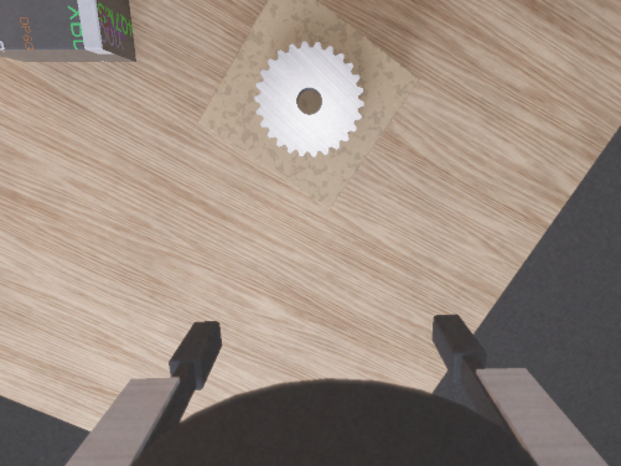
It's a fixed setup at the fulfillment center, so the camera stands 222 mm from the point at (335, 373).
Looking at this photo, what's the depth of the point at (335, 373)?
222 mm
